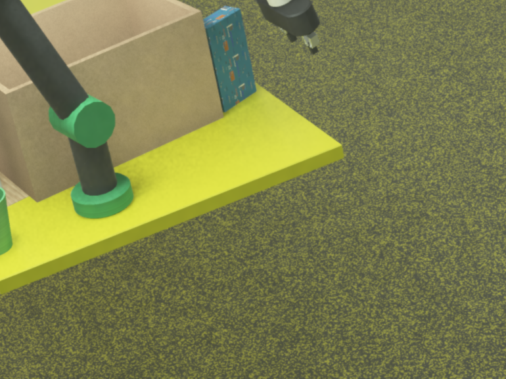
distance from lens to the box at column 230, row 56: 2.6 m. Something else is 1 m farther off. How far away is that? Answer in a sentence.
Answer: That would be 3.6 m.
